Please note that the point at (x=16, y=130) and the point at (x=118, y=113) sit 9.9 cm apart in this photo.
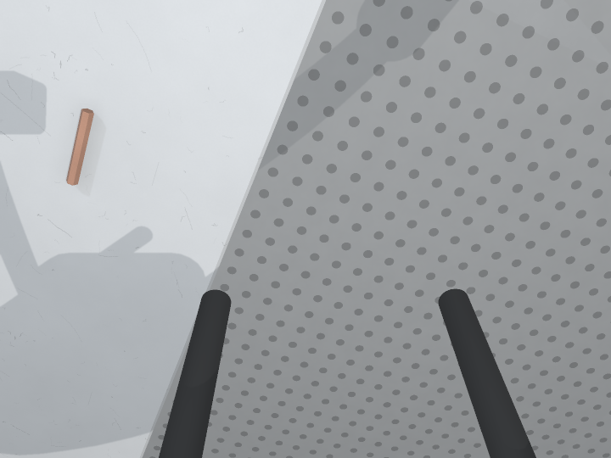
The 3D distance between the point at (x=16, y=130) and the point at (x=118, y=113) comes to 9.9 cm.
